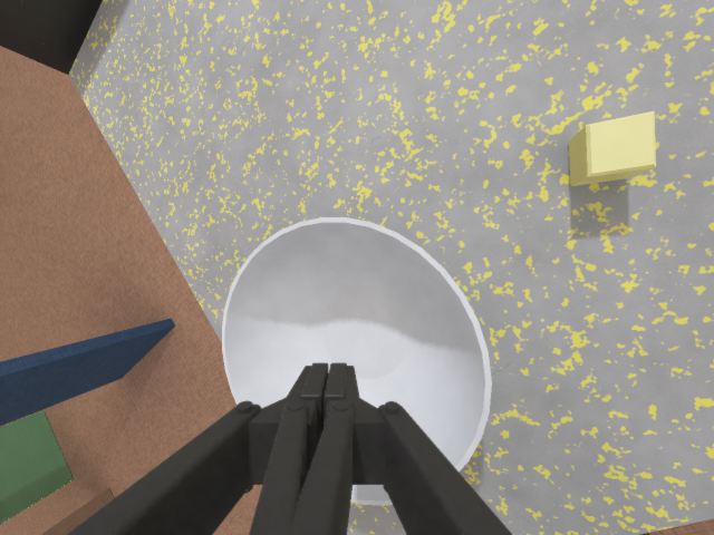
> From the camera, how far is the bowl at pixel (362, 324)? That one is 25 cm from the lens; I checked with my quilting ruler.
25 cm.
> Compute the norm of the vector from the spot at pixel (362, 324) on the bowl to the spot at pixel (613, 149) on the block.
About 21 cm.
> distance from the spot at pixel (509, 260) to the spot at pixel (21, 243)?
About 308.8 cm.
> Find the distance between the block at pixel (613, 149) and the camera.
About 15.5 cm.
